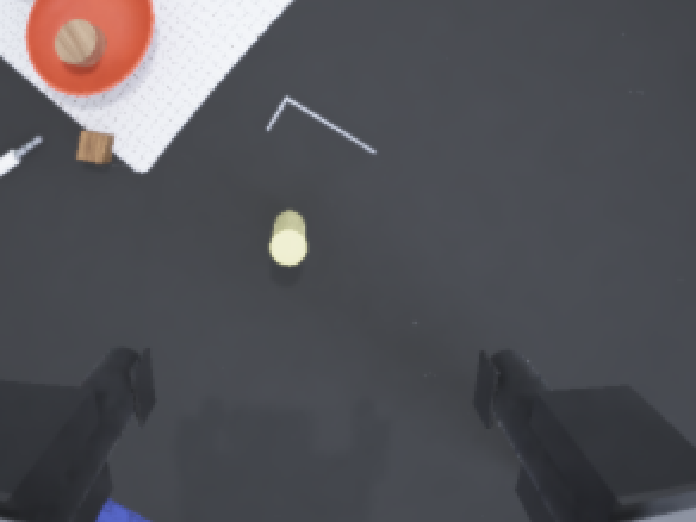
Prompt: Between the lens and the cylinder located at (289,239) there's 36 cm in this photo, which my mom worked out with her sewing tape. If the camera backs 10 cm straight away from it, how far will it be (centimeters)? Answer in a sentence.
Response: It works out to 46 cm.

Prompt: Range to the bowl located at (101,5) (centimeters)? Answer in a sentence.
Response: The distance between the lens and the bowl located at (101,5) is 37.1 cm.

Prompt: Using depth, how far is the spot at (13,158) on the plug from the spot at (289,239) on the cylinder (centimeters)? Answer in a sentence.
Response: Between the spot at (13,158) on the plug and the spot at (289,239) on the cylinder, the distance is 25.3 cm.

